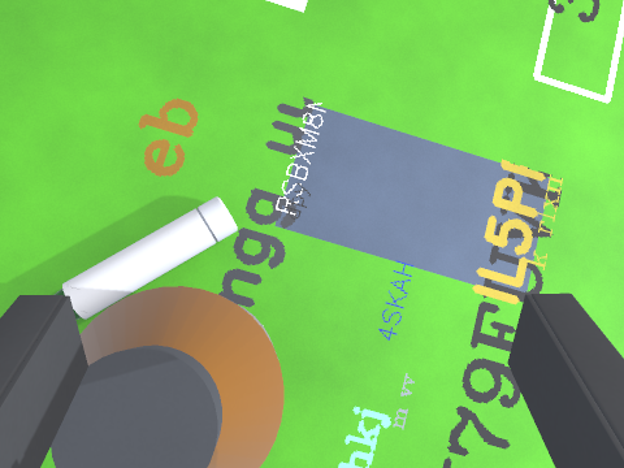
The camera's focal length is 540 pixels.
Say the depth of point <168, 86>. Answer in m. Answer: approx. 0.254 m
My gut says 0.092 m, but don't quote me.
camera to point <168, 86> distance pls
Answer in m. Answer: approx. 0.254 m
